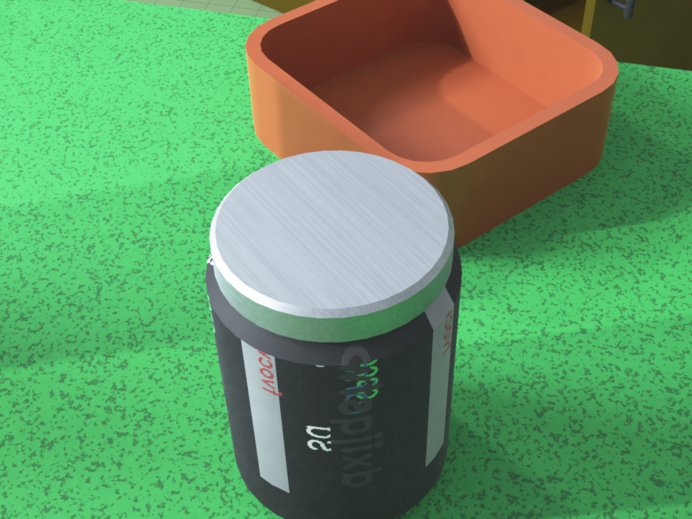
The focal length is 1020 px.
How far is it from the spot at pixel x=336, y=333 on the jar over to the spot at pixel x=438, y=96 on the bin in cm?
30.3cm
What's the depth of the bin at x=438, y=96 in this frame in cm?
58.4cm
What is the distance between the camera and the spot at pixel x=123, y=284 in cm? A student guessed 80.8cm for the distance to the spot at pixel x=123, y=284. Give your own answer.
48.6cm
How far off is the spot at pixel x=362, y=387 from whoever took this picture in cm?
32.4cm
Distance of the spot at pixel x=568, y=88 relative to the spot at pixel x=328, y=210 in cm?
26.3cm
